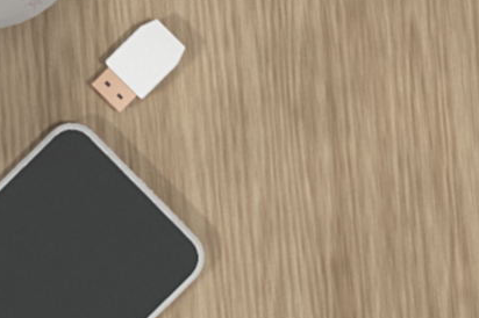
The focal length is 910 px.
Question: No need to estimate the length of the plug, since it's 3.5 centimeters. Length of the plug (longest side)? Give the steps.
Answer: Actual size = 3.5 cm, as given
No estimate is needed, so the answer is 3.5 cm.
